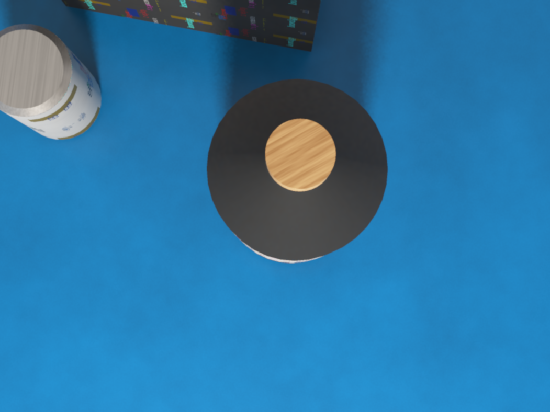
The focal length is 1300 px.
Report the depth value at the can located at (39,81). around 28.8 inches
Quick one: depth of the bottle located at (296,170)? around 21.7 inches
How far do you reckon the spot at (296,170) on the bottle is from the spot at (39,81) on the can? around 9.3 inches
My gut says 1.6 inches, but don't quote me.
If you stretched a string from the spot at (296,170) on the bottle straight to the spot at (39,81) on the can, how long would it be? around 9.3 inches
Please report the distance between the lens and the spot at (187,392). around 33.7 inches
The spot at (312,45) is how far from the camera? around 33.2 inches
